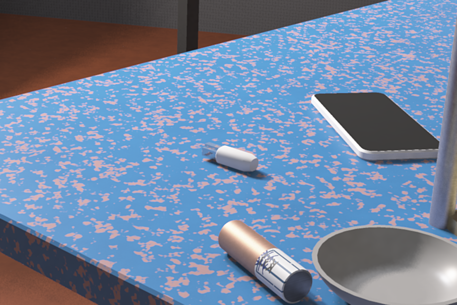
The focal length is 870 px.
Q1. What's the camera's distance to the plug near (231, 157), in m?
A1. Around 0.661 meters.

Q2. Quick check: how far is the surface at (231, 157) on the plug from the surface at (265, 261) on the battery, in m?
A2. I get 0.179 meters.

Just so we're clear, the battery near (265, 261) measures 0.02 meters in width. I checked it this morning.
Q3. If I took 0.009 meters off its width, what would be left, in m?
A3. It works out to 0.011 meters.

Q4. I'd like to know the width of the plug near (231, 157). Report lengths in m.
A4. 0.013 meters wide.

